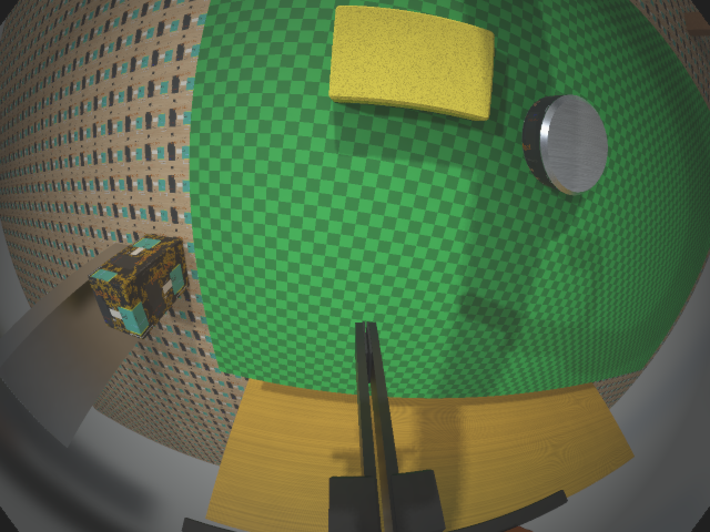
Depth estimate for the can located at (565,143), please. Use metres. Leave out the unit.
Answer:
0.14
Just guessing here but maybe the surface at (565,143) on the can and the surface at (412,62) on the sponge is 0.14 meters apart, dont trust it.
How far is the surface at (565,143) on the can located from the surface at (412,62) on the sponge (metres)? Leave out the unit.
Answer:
0.13
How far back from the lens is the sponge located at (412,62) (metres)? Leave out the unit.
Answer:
0.13
